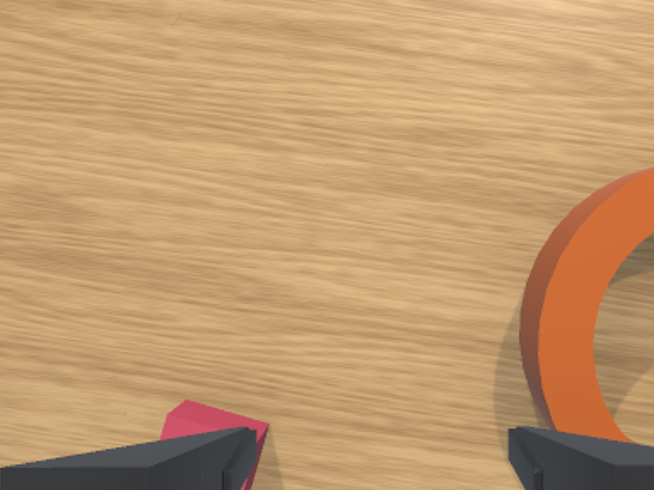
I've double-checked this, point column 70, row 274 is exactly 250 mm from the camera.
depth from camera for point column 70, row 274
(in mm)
250 mm
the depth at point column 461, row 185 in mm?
approximately 228 mm
